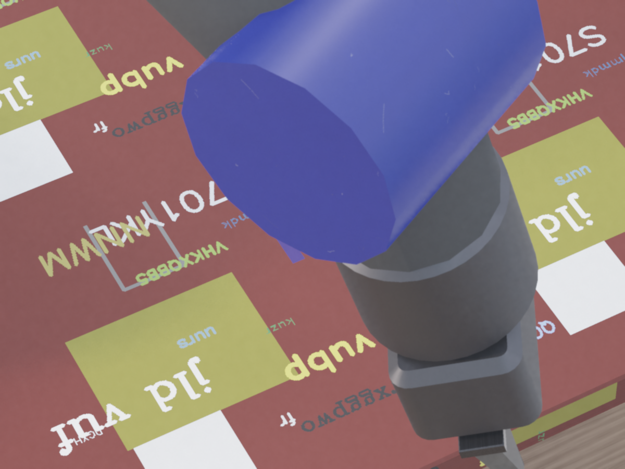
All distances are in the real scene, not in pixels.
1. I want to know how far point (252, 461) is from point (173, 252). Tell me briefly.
Point (252, 461) and point (173, 252) are 0.168 m apart.
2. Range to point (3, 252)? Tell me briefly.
The camera sees point (3, 252) at a depth of 1.526 m.
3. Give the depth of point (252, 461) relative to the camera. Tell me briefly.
The distance from the camera to point (252, 461) is 1.418 m.
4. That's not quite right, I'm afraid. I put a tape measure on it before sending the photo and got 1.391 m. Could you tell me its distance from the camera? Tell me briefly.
The range from the camera to point (252, 461) is 1.391 m.
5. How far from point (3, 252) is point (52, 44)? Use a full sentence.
Taking depth into account, point (52, 44) and point (3, 252) are 0.18 m apart.
